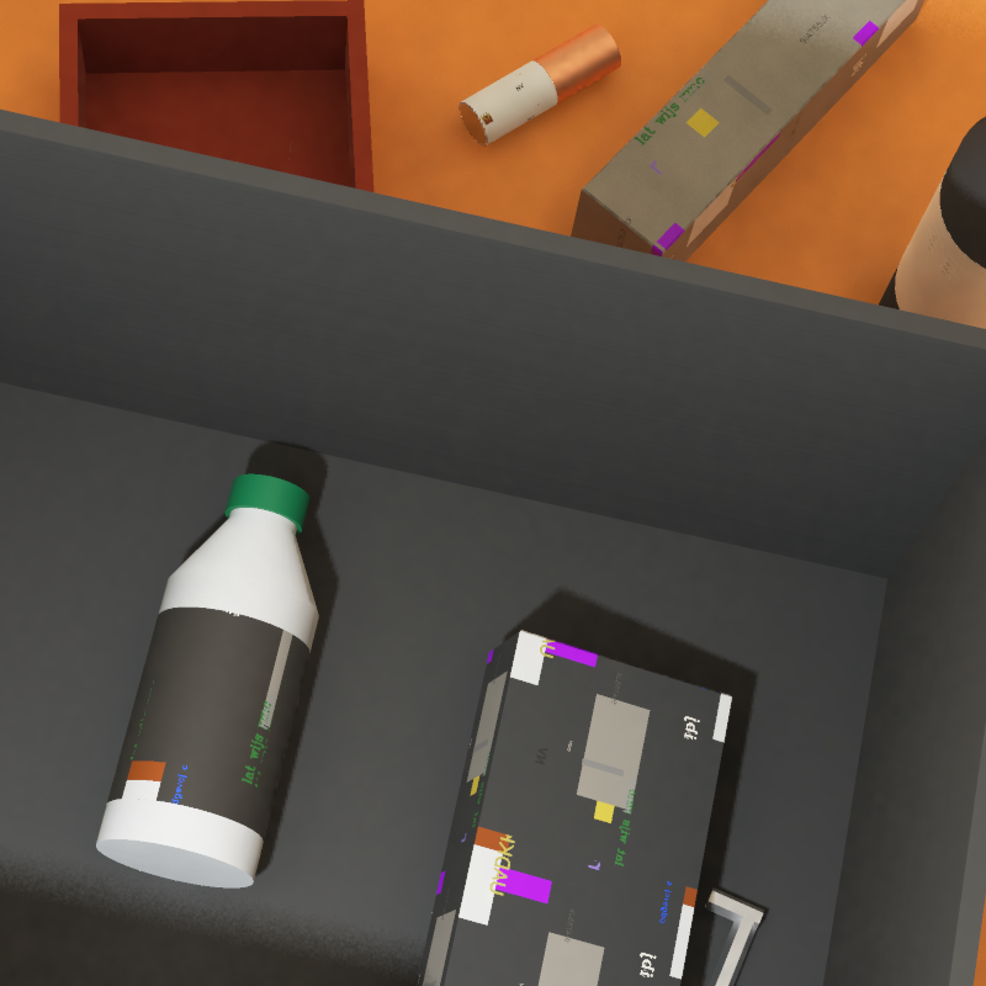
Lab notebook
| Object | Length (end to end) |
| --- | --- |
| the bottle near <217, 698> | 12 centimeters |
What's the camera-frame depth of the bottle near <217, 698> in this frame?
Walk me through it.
Physical span ≈ 12.0 cm, as given
Opposite edges: (171, 877), (271, 477)
Span in the image = √((271 - 171)² + (877 - 477)²) = 412 px
Focal length ≈ 2520 px
Distance = focal length · physical span / span in the image = 2520 · 12.0 / 412 = 73.4 cm
